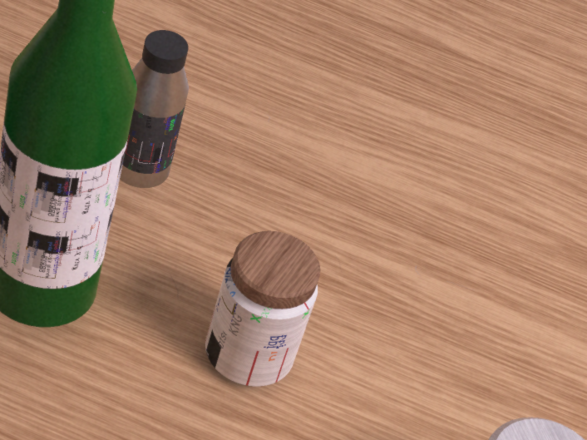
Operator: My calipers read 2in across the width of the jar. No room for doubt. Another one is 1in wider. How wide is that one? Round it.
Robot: Going by the figure you gave, it's 3in.
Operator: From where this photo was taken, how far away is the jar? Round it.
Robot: The depth is 35in.
